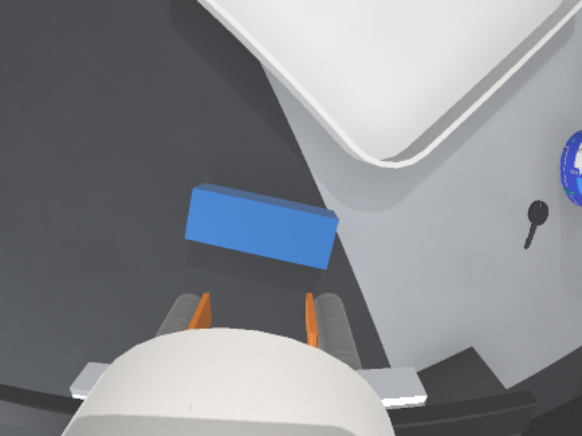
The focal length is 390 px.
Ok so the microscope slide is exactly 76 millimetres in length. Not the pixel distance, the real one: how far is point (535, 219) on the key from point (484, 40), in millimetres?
163 millimetres
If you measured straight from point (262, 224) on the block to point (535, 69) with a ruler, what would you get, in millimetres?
279 millimetres
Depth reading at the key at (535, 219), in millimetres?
308 millimetres
